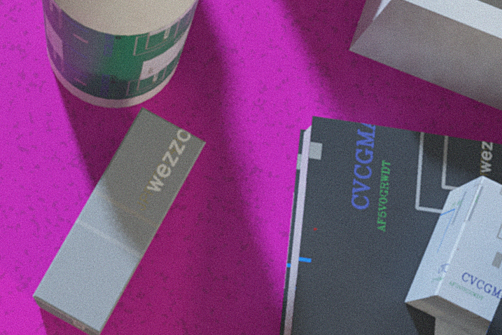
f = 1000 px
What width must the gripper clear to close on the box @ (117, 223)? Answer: ~3.1 centimetres
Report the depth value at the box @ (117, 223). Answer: ~40.9 centimetres
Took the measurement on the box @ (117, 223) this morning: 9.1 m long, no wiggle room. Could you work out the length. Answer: It looks closer to 9.1 centimetres, so I'd double-check that 9.1 m.
